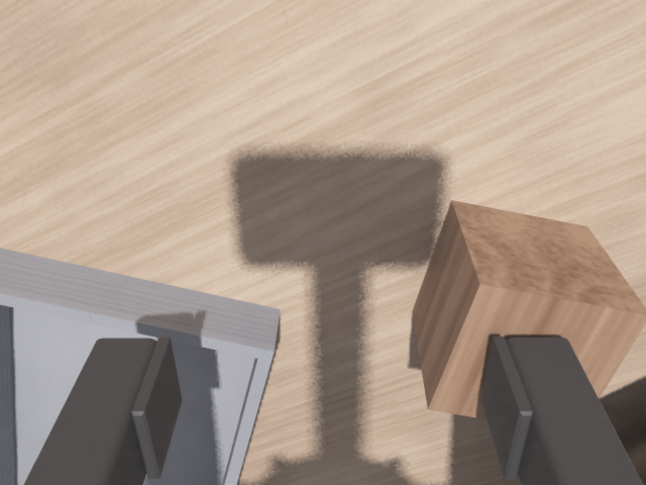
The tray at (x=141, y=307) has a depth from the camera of 14.8 cm.
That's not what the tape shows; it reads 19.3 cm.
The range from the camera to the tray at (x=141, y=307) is 19.3 cm.
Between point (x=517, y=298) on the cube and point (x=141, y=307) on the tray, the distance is 11.7 cm.
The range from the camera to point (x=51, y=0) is 15.8 cm.
